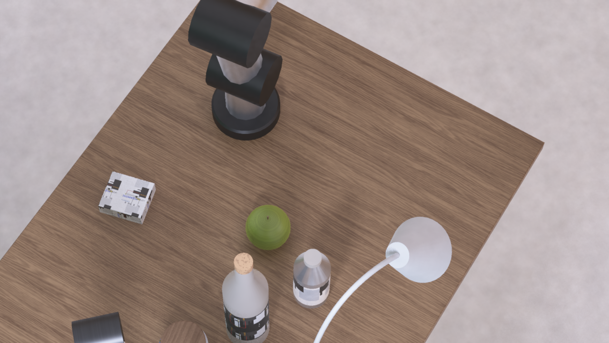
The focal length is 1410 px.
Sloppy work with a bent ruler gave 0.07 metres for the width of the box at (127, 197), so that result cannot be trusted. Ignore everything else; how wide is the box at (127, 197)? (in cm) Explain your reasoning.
Depth ≈ 255.2 cm
Endpoints: (104, 191), (149, 204)
Apparent size = √((149 - 104)² + (204 - 191)²) = 47 px
Physical size = depth · apparent size / focal length = 255.2 · 47 / 1410 = 8.5 cm
